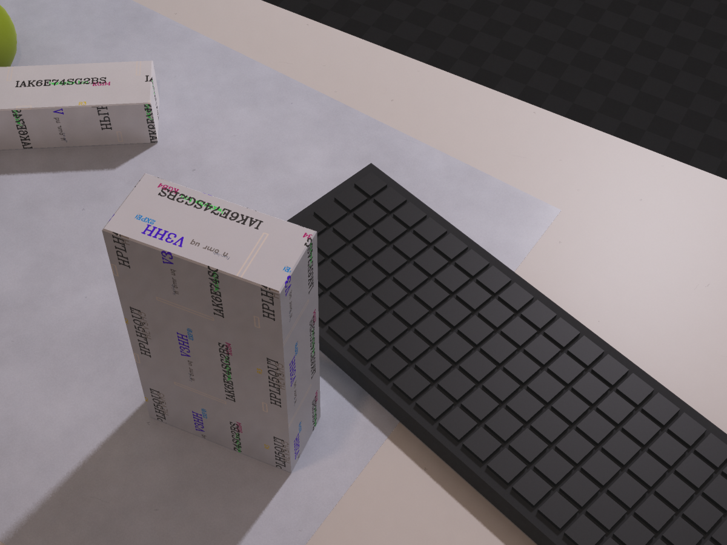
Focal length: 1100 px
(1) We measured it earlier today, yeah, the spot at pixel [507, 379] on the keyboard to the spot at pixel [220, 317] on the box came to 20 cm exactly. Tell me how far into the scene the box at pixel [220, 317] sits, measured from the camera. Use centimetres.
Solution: 53.2 centimetres
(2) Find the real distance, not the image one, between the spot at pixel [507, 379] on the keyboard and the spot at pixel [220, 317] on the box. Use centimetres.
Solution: 20 centimetres
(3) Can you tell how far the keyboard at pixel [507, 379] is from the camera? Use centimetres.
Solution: 65.2 centimetres
